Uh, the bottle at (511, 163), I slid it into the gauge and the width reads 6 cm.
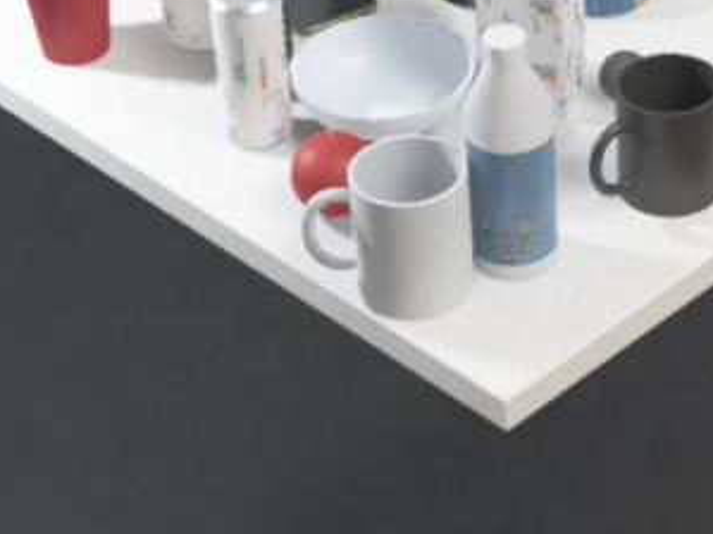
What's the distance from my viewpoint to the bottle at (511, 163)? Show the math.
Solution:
Actual size ≈ 6.0 cm (given)
Endpoints: (466, 156), (554, 150)
Size in the image = √((554 - 466)² + (156 - 150)²) = 88 px
Focal length ≈ 2870 px
Distance = focal length · actual size / size in the image = 2870 · 6.0 / 88 = 195.7 cm
